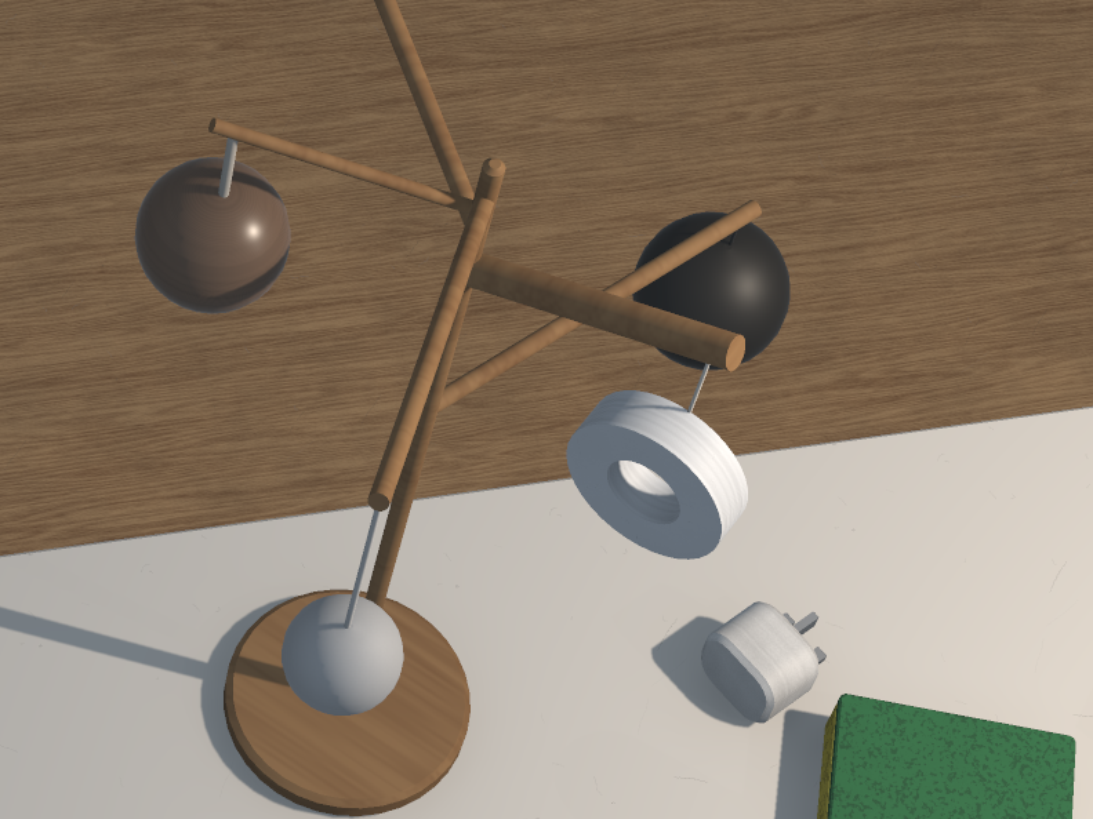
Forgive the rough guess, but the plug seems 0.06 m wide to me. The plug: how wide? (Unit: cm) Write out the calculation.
Distance ≈ 173.3 cm
Opposite edges: (720, 690), (818, 620)
Apparent size = sqrt((818 - 720)^2 + (690 - 620)^2) = 120 px
Focal length ≈ 3800 px
Physical size = distance * apparent size / focal length = 173.3 * 120 / 3800 = 5.5 cm
